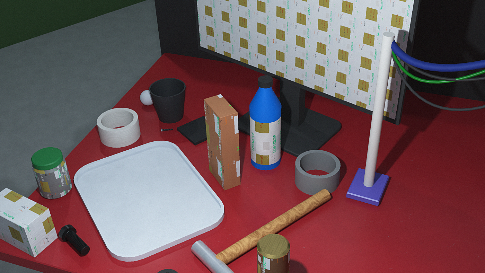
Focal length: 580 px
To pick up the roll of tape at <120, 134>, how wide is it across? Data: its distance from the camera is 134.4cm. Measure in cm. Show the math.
Depth: about 134.4 cm, as given
Edge pixels: (98, 131), (138, 123)
Size in the image = sqrt((138 - 98)^2 + (131 - 123)^2) = 41 px
Real size = depth * size in the image / focal length = 134.4 * 41 / 580 = 9.5 cm
